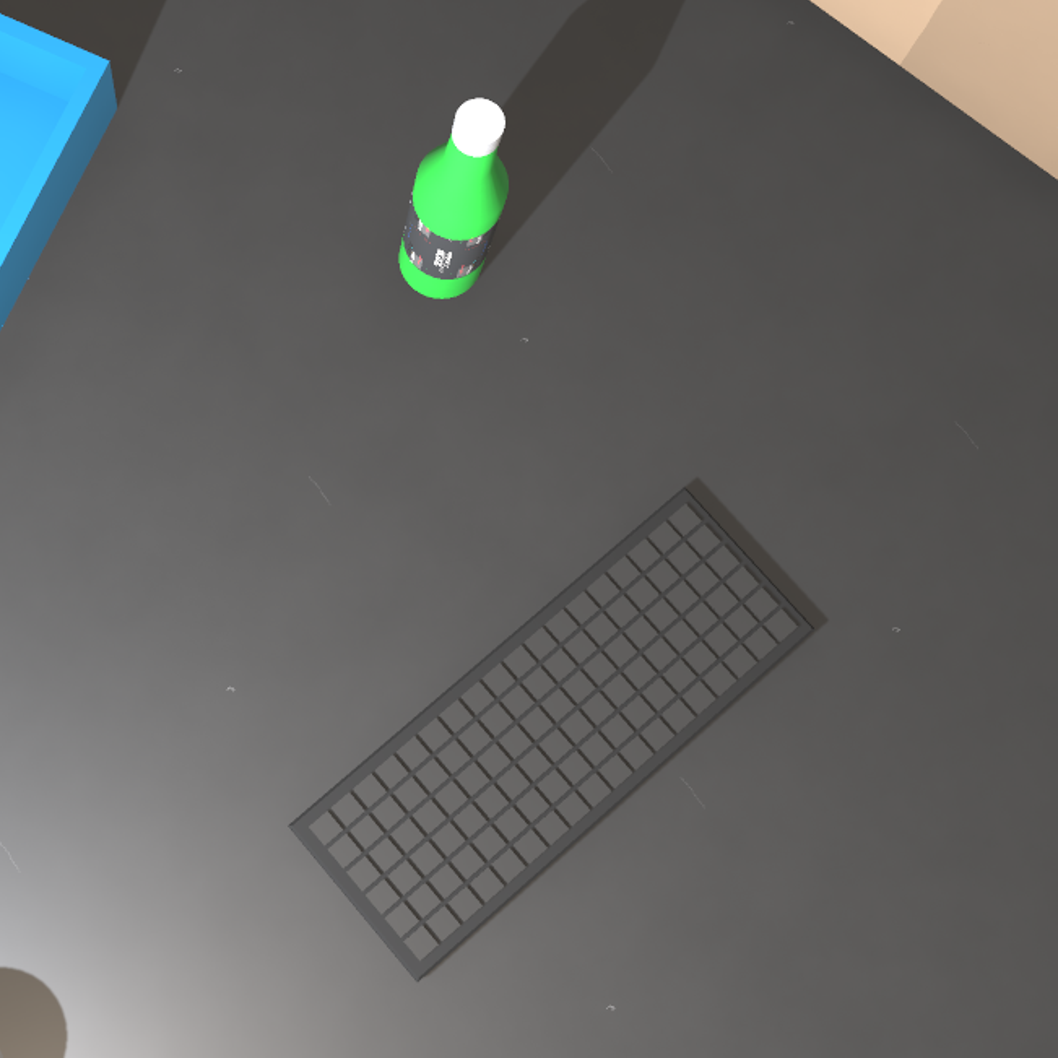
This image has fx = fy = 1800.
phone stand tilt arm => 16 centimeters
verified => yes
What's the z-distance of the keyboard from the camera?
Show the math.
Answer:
Physical size ≈ 12.8 cm
Edge pixels: (485, 657), (615, 805)
Apparent size = √((615 - 485)² + (805 - 657)²) = 197 px
Distance = focal length × physical size / apparent size = 1800 × 12.8 / 197 = 117.0 cm
